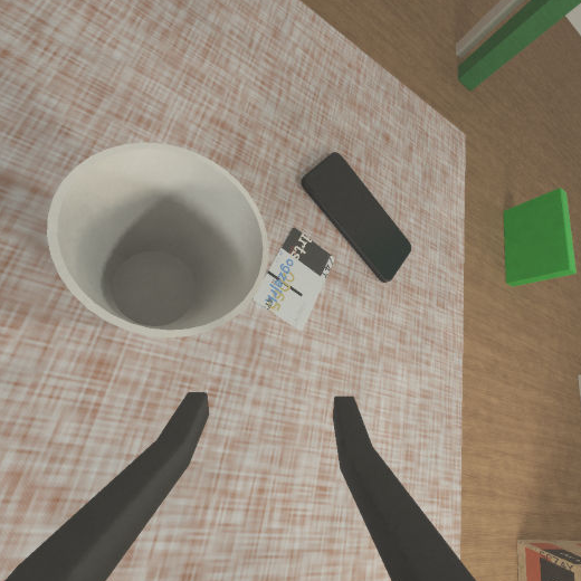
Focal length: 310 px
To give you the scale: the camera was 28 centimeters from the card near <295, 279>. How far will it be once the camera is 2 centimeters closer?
26 centimeters.
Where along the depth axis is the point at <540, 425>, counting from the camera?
147.4 centimeters.
